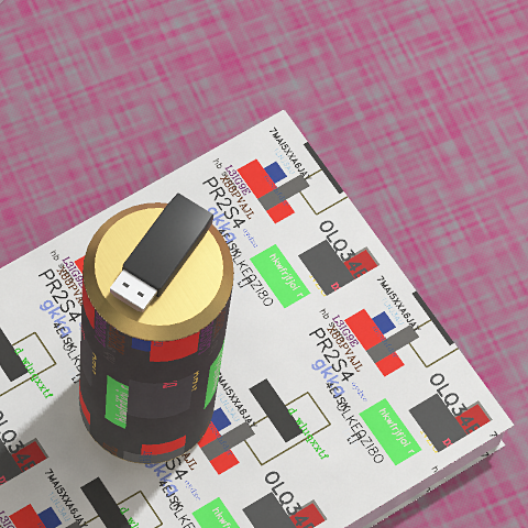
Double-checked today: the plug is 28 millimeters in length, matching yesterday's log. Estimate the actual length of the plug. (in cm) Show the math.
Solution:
Actual span ≈ 2.8 cm (your figure)
Answer: 2.8 cm
